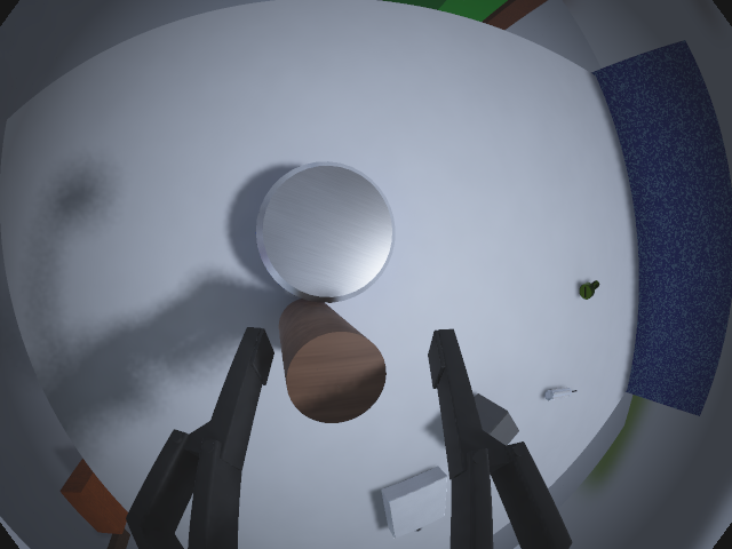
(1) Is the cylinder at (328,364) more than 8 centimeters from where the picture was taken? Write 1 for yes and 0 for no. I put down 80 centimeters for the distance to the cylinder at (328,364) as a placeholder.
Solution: 1
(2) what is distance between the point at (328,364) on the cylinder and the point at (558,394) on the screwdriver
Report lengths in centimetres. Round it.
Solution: 36 centimeters
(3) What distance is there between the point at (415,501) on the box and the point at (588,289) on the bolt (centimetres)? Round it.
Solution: 34 centimeters
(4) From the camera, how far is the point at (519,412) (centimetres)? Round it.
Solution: 28 centimeters
